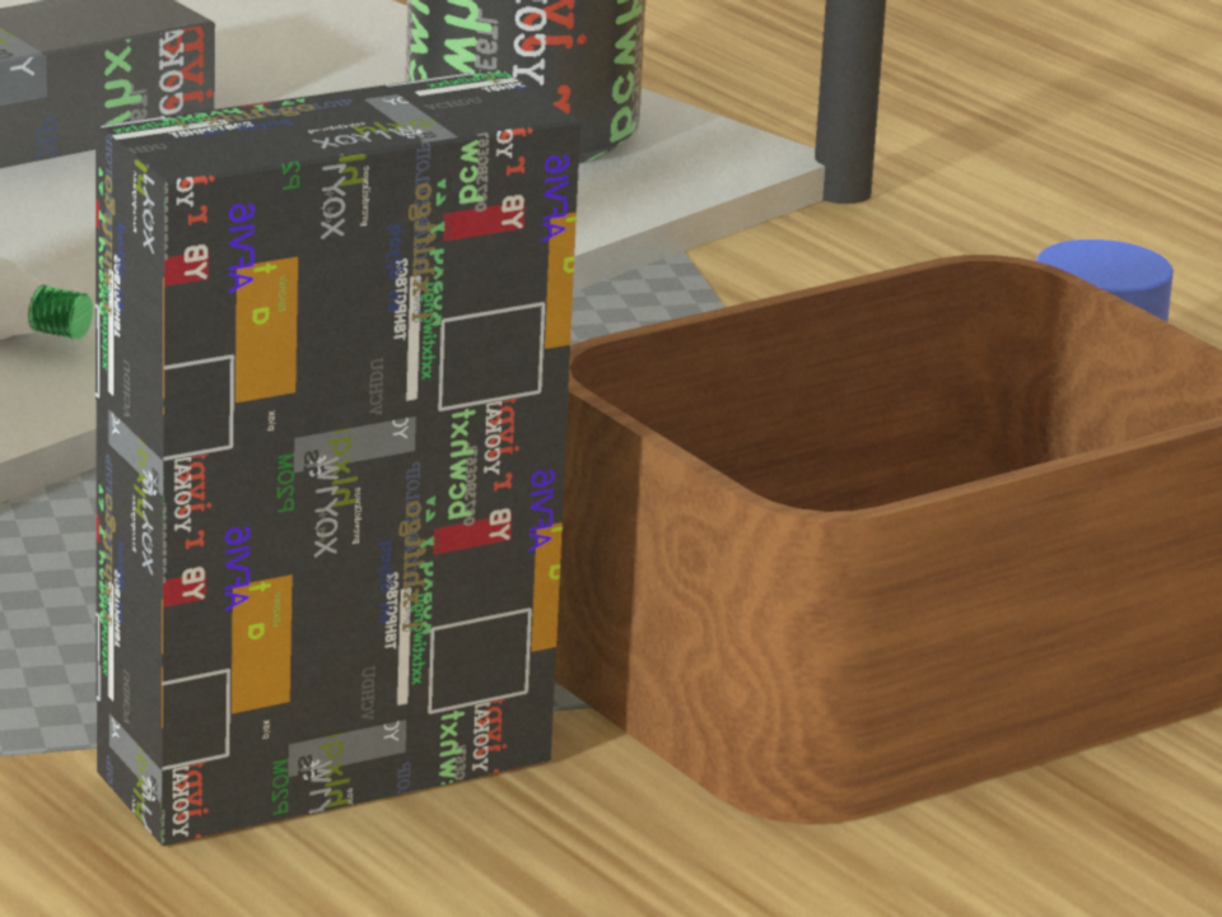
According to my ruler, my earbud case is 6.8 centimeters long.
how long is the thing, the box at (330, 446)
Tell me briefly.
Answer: Roughly 17.1 centimeters at its longest.
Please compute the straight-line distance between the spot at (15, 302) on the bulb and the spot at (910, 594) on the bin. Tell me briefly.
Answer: Looks like 32.9 centimeters.
